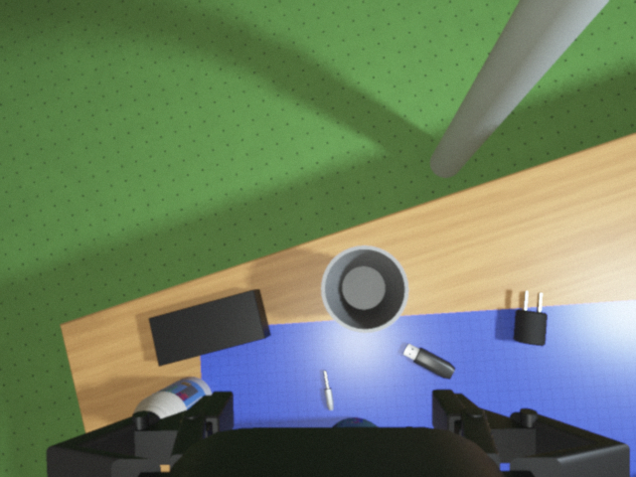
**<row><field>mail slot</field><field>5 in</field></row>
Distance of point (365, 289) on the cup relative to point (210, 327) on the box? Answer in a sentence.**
The vector from point (210, 327) on the box to point (365, 289) on the cup has a length of 6 in.

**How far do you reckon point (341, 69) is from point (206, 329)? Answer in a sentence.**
The segment joining point (341, 69) and point (206, 329) has a length of 44 in.

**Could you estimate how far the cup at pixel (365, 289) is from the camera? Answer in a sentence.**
The camera is separated from the cup at pixel (365, 289) by 17 in.

